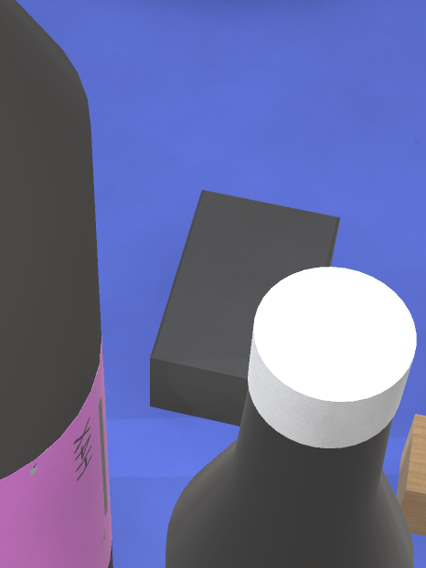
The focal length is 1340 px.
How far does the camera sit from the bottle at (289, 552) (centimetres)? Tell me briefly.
The bottle at (289, 552) sits about 28.4 centimetres away.
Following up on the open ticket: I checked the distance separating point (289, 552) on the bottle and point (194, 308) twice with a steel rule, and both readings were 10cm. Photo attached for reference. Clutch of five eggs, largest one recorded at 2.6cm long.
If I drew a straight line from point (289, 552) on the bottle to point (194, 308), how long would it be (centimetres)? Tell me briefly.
You said it's 10 centimetres.
